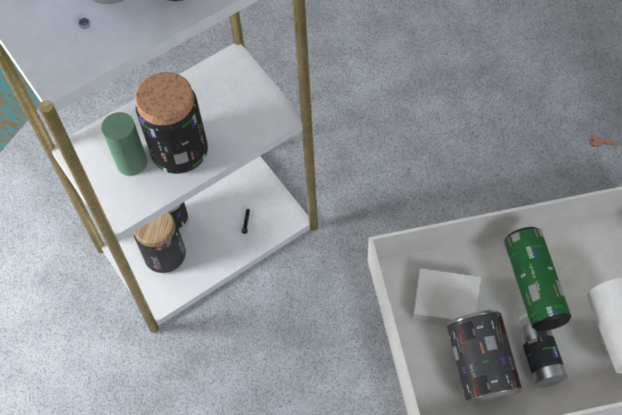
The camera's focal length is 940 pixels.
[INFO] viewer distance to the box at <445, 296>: 130.3 cm
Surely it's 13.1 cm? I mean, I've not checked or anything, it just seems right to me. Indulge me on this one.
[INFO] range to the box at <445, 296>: 130.3 cm
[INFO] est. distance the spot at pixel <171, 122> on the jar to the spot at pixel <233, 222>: 38.1 cm
